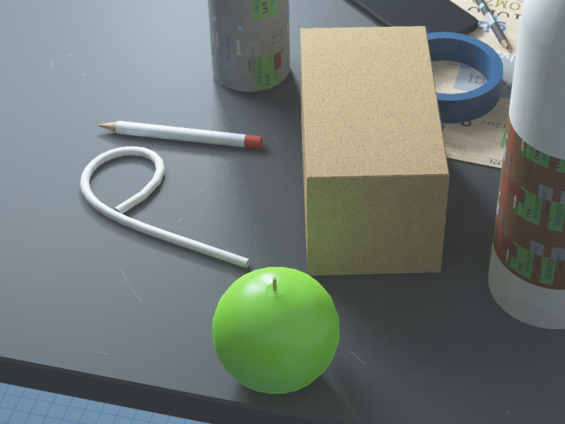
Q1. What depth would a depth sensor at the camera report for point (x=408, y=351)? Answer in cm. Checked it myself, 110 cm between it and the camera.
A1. 110 cm.

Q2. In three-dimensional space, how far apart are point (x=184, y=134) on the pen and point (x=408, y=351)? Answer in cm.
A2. I get 33 cm.

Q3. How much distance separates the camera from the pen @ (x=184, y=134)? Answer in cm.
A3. That's 129 cm.

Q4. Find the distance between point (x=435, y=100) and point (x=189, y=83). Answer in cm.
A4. I get 31 cm.

